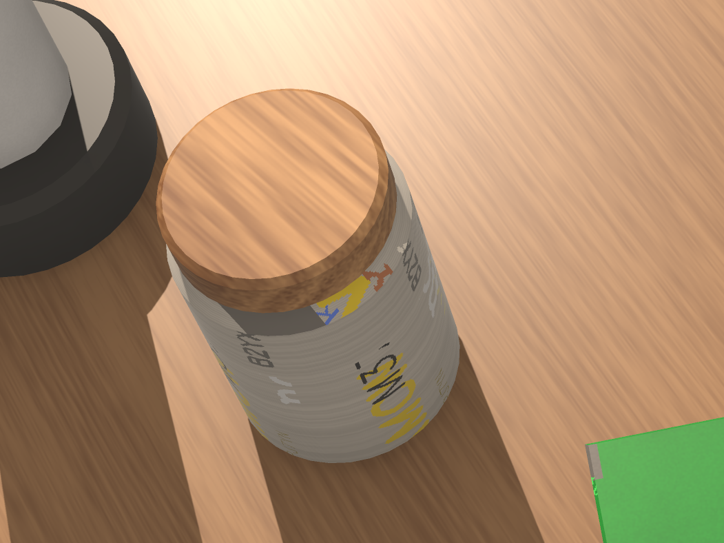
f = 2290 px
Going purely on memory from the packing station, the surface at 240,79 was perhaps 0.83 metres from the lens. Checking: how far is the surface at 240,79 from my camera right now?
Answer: Approx. 0.701 metres.
